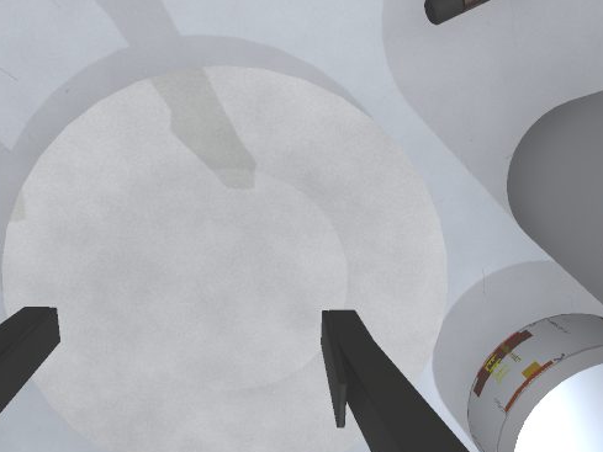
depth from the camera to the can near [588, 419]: 18.5 centimetres
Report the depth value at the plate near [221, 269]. 19 centimetres
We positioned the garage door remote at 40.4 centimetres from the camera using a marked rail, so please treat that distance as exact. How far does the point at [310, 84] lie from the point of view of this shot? 16.5 centimetres
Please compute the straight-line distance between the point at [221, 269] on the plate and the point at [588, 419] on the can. 14.9 centimetres
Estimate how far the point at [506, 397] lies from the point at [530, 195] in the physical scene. 7.9 centimetres
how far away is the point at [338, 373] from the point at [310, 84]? 9.9 centimetres
